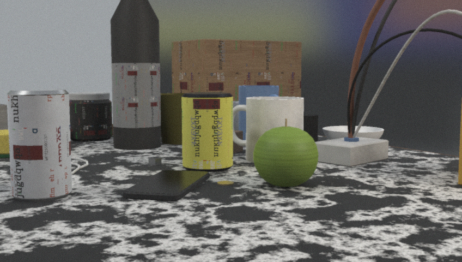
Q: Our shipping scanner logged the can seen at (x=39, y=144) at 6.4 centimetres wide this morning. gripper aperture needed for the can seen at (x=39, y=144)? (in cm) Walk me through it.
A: True size ≈ 6.4 cm (as stated)
Answer: 6.4 cm
